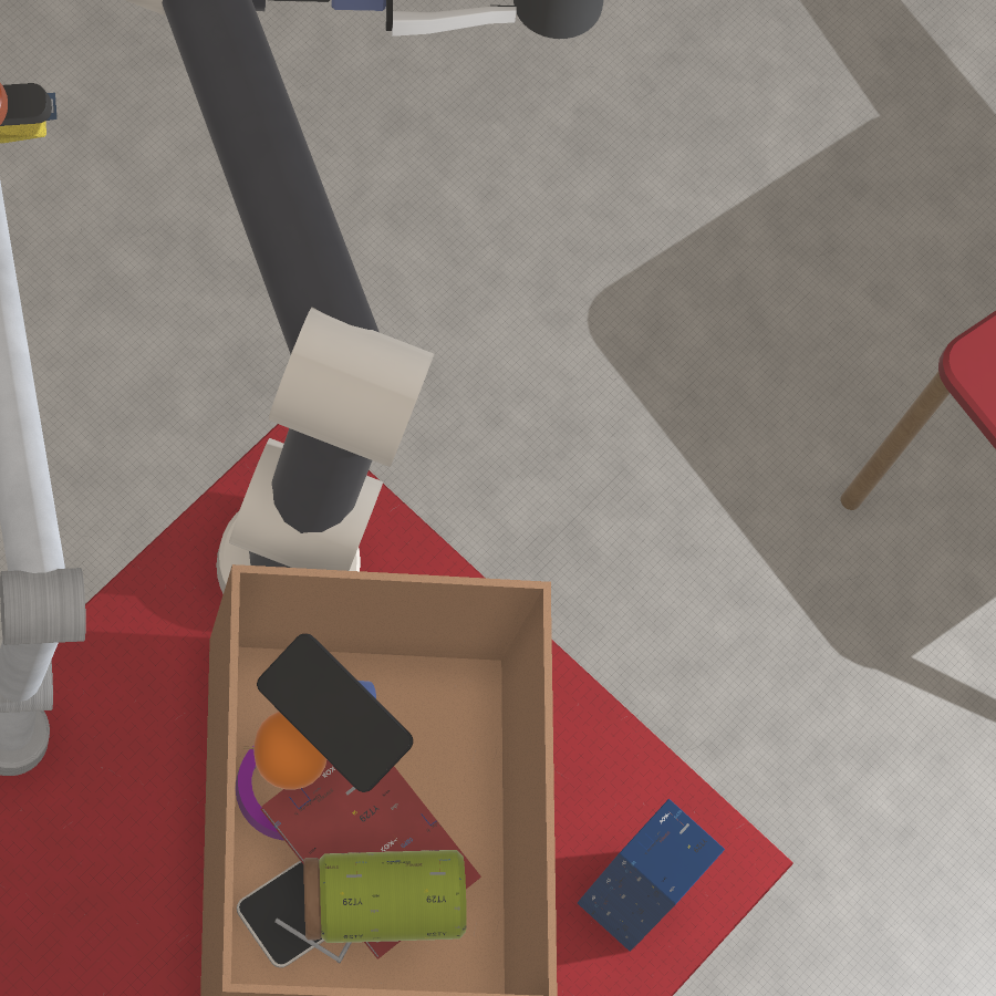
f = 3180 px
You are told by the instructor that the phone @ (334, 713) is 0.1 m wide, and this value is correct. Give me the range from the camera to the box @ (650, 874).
4.07 m
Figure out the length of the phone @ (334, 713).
0.21 m
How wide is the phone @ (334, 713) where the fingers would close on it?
0.1 m
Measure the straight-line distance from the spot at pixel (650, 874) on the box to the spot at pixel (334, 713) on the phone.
0.45 m
